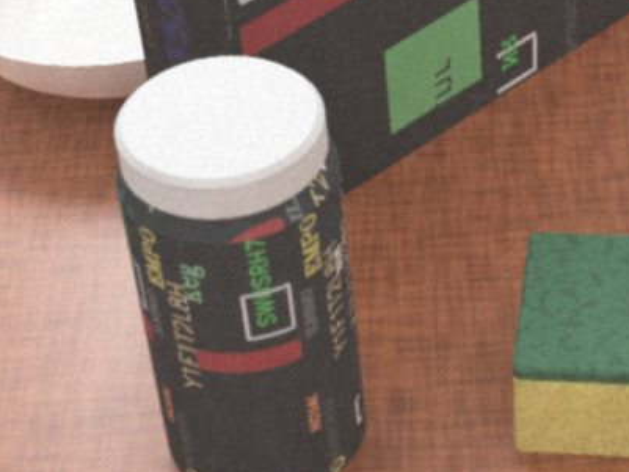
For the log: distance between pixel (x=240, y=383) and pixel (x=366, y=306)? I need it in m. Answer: about 0.116m
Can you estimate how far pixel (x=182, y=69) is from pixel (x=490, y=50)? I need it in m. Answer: about 0.208m
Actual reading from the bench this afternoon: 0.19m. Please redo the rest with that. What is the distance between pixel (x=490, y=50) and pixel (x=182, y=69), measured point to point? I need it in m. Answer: 0.19m
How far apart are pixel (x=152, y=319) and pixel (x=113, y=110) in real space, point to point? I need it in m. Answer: about 0.201m
